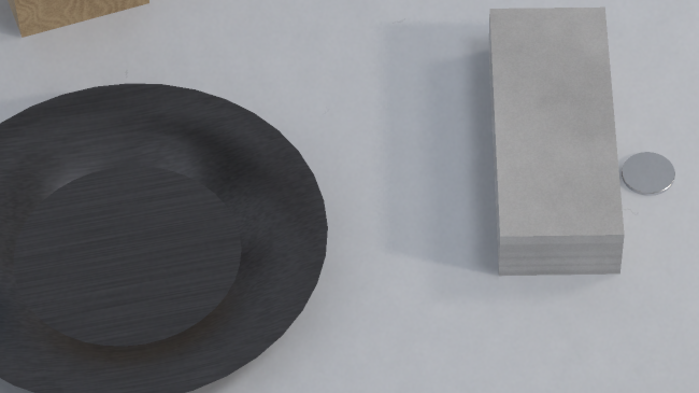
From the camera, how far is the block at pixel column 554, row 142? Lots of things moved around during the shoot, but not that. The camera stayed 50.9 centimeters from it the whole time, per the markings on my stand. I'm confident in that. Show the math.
Distance from the camera ~ 50.9 cm (your figure)
No estimate is needed, so the answer is 50.9 cm.
